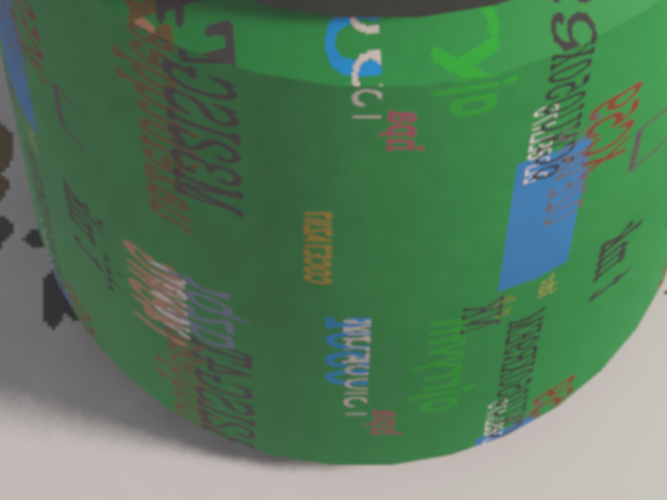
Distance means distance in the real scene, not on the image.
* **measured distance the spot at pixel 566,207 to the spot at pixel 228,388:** 2.4 inches
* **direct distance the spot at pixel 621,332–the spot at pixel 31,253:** 2.9 inches
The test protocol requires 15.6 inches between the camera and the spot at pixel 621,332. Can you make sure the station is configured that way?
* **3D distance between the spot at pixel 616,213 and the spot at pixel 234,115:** 2.2 inches
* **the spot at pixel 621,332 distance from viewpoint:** 14.7 inches
